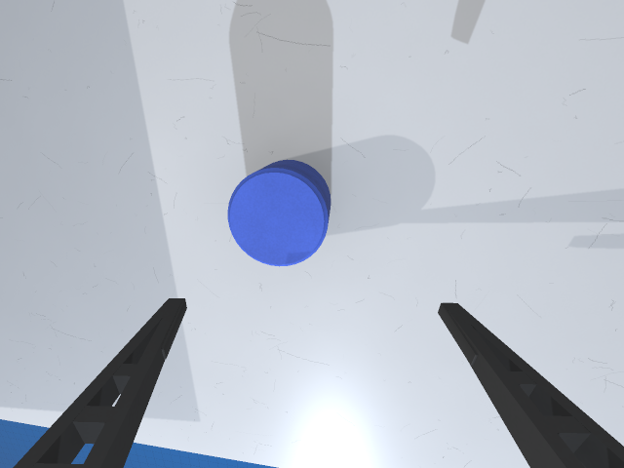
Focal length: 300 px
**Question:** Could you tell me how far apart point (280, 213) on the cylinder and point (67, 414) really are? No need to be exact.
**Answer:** Looks like 8 cm.

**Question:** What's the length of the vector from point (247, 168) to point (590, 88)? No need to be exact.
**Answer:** They're about 13 cm apart.

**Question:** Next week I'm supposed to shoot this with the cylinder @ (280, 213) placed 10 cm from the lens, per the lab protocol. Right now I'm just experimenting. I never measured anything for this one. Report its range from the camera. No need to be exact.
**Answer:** The camera is 11 cm from the cylinder @ (280, 213).

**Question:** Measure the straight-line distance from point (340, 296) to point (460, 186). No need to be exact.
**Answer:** Around 7 cm, point to point.

